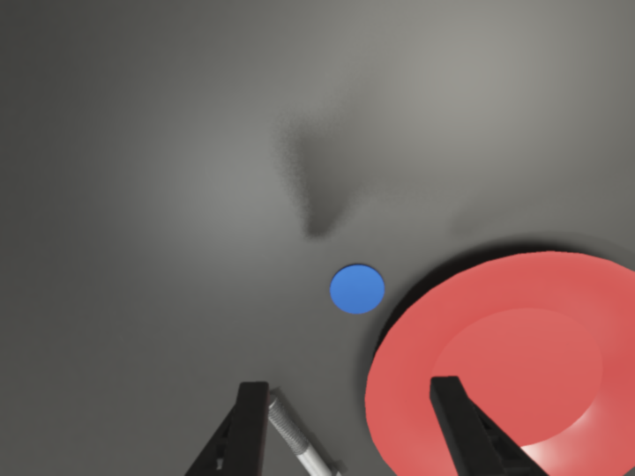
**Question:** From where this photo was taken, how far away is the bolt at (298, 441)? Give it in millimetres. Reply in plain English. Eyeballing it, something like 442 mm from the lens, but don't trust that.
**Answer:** Approximately 248 mm.

